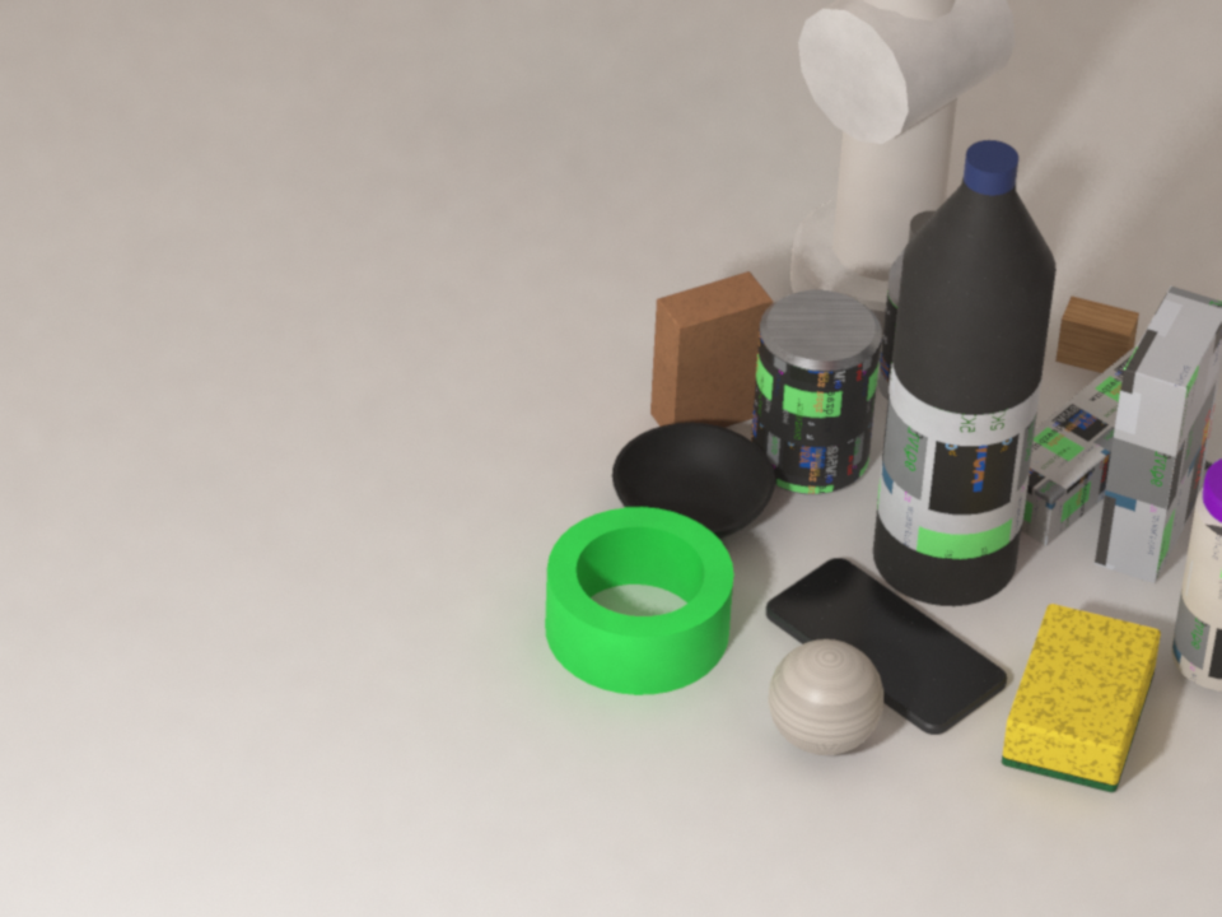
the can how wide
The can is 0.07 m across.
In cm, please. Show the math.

Actual size = 7.0 cm (from the question)
No estimate is needed, so the answer is 7.0 cm.
